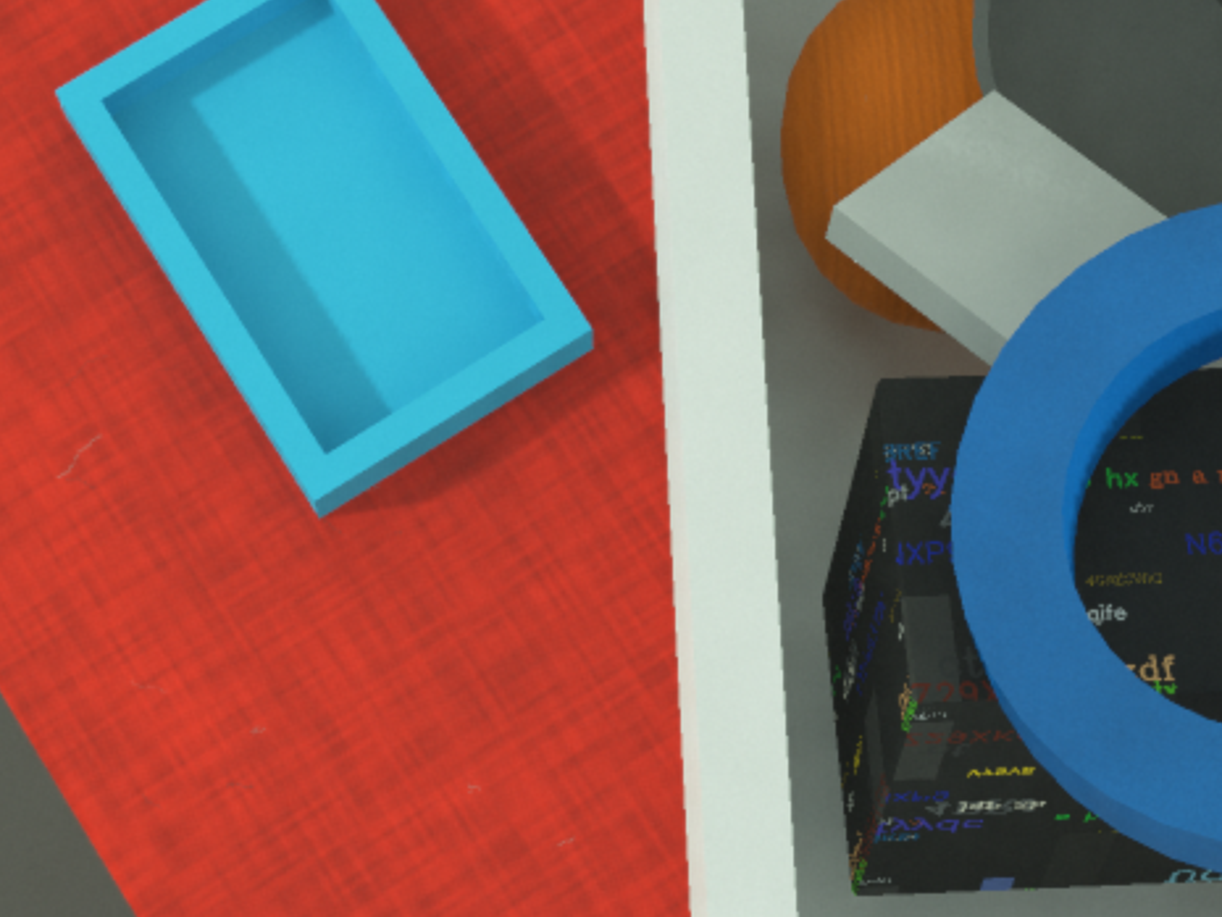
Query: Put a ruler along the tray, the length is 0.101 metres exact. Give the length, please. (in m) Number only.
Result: 0.101
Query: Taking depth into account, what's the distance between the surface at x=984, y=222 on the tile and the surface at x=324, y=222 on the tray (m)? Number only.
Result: 0.163
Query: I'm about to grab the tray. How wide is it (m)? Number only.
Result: 0.063
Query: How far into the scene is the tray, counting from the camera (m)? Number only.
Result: 0.874
